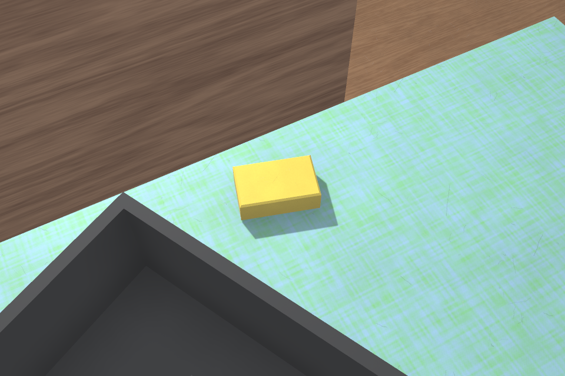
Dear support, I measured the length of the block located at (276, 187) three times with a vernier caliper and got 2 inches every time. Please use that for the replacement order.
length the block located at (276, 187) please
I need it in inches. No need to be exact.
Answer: 2 inches
